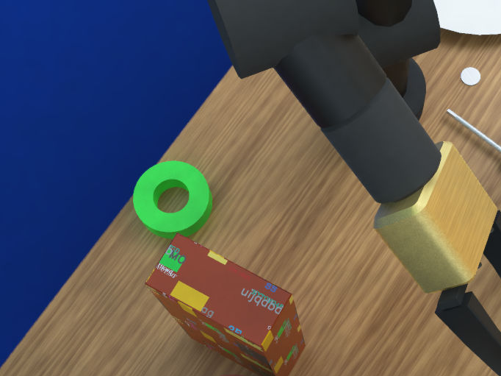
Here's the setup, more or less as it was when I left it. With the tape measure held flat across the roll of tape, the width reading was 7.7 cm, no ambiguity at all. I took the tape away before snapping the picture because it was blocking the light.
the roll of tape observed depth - 91.9 cm
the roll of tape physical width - 7.7 cm
